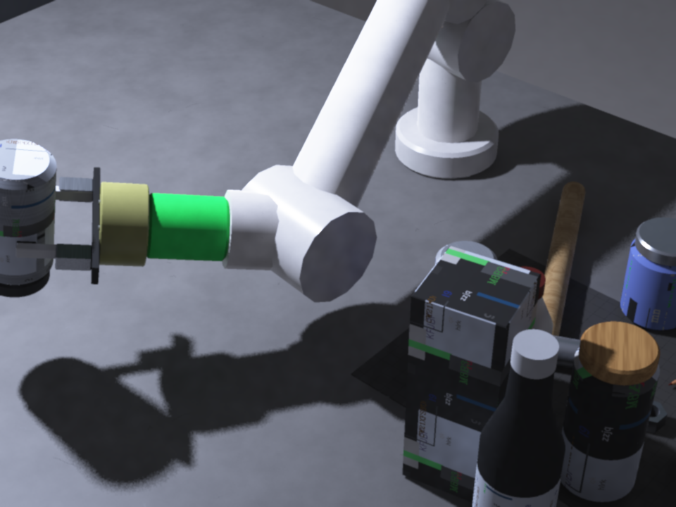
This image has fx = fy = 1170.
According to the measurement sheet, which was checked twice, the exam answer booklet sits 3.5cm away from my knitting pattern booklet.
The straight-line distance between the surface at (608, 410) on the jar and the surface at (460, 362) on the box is 12cm.
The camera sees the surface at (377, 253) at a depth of 122.5cm.
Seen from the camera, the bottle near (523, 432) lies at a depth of 79.1cm.
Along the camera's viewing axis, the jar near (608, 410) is 88.9cm out.
